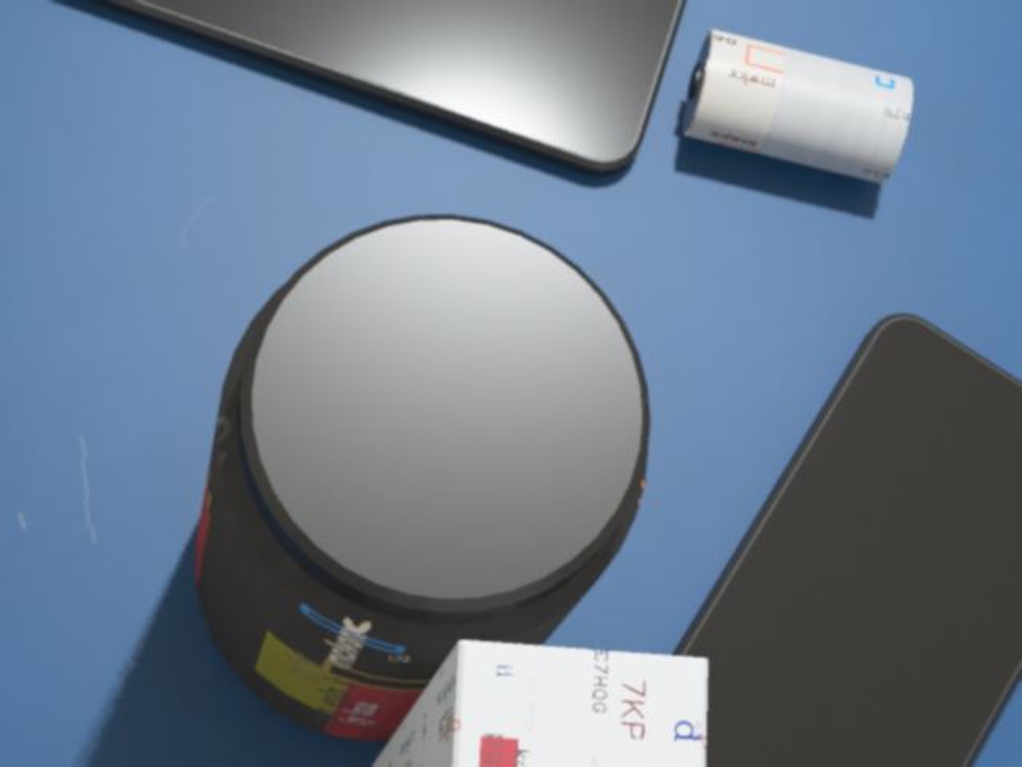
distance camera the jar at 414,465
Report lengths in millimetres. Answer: 475 millimeters.
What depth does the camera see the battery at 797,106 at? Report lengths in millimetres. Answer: 628 millimeters.
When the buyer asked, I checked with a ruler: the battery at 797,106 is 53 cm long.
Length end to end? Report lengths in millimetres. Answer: Roughly 53 millimeters. The 53 cm figure must have the wrong number or unit.
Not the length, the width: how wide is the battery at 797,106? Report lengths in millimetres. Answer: 26 millimeters.
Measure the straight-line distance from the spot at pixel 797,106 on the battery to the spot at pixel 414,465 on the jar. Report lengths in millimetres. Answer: 193 millimeters.
